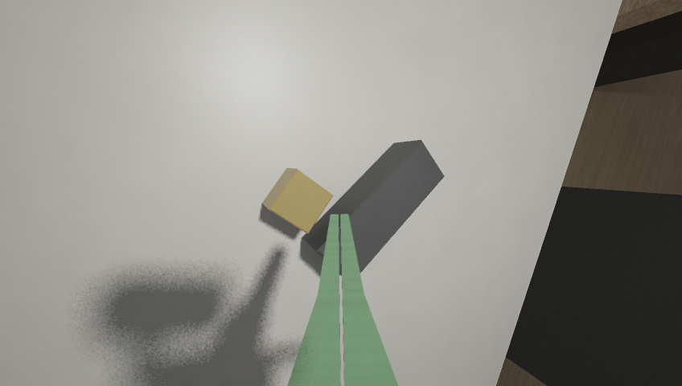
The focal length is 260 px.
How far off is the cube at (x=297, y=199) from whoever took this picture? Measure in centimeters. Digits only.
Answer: 16.1
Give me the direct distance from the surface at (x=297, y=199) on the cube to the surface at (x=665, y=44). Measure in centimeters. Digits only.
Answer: 222.9
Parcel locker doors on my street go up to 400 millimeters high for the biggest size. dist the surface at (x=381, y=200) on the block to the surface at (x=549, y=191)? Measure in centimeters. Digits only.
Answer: 26.9
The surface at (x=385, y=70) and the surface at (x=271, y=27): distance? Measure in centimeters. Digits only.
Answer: 9.1
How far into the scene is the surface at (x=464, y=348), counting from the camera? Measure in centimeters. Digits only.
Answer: 28.6
